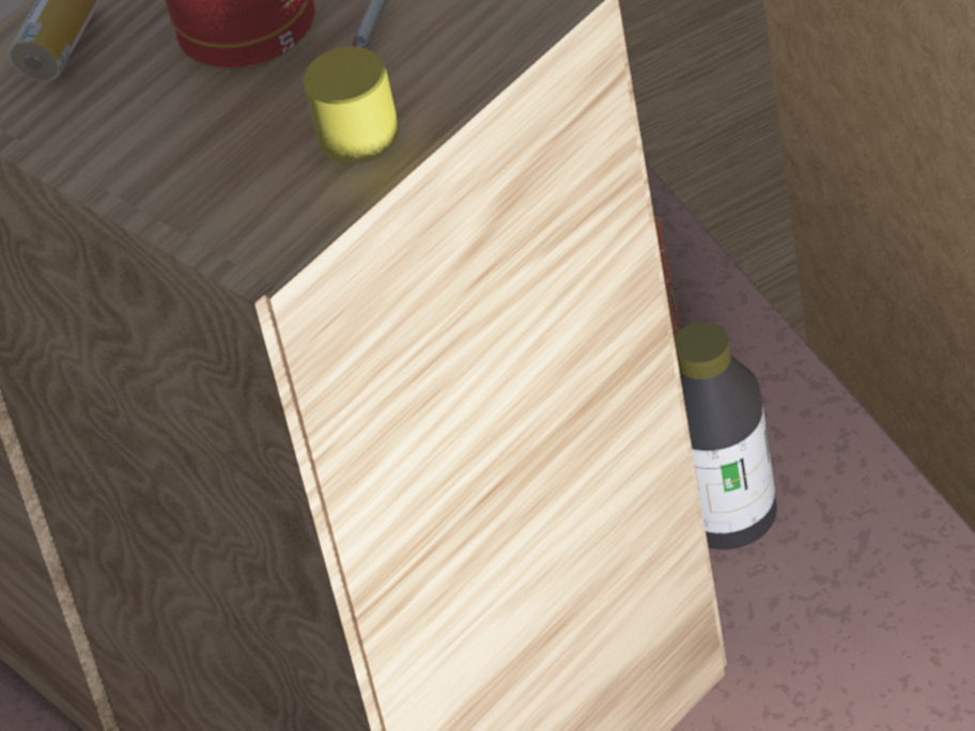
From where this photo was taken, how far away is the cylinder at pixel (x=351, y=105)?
1.7 metres
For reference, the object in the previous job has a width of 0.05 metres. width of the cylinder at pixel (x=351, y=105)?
0.04 metres
